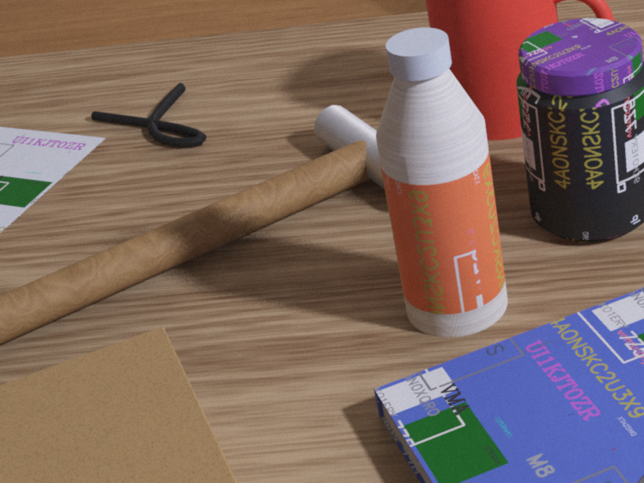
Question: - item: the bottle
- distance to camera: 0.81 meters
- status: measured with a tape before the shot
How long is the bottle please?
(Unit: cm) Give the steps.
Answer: Distance ≈ 81.0 cm (as stated)
Edges: (413, 29), (464, 335)
Size in pixels = √((464 − 413)² + (335 − 29)²) = 310 px
Focal length ≈ 1360 px
True size = distance × size in pixels ÷ focal length = 81.0 × 310 ÷ 1360 = 18.5 cm
